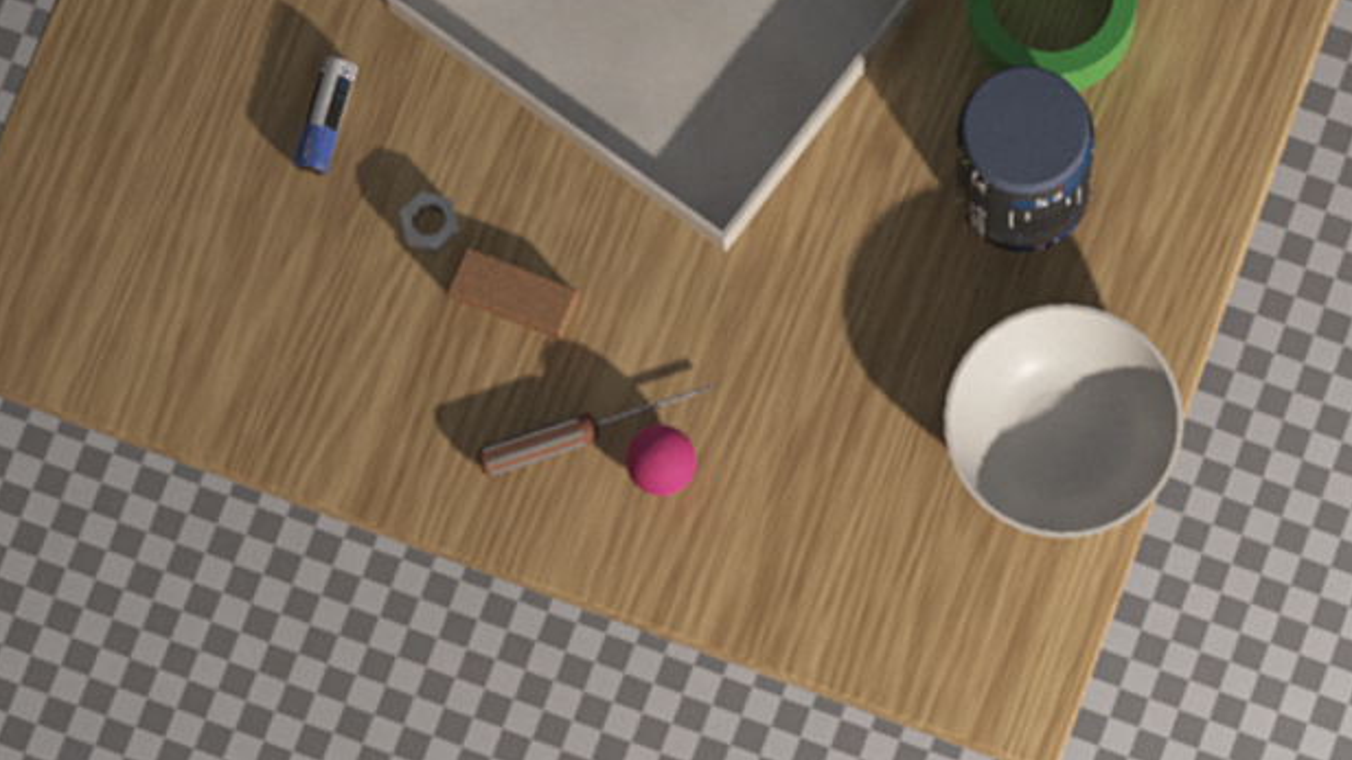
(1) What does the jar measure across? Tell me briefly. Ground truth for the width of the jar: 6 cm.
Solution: 6 cm wide.
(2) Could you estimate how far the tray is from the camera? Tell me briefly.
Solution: The camera is 325 cm from the tray.
